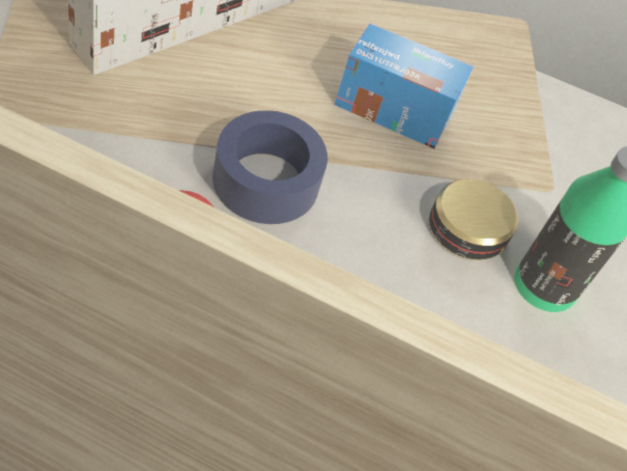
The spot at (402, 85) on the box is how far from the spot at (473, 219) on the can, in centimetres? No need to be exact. 16
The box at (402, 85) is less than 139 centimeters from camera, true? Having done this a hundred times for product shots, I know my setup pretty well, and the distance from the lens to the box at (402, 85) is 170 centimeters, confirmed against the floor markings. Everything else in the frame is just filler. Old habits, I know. no
